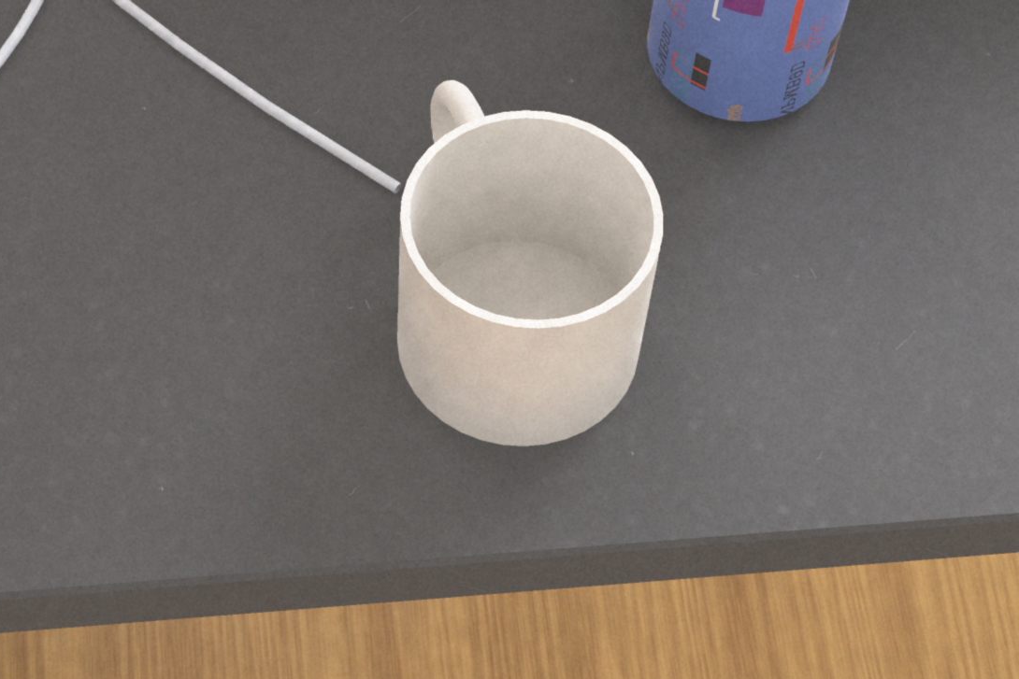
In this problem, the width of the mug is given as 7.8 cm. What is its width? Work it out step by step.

Physical size = 7.8 cm (given)
Answer: 7.8 cm
